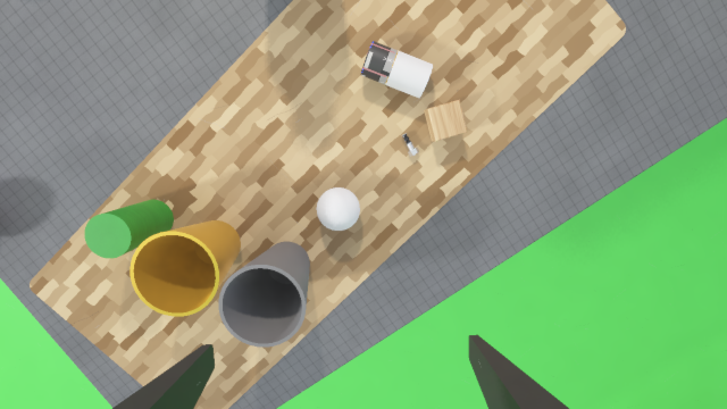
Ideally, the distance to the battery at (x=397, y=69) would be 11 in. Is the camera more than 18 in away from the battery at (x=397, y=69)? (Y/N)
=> N
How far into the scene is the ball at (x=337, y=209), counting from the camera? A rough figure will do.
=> around 15 in
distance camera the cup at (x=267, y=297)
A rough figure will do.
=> around 16 in
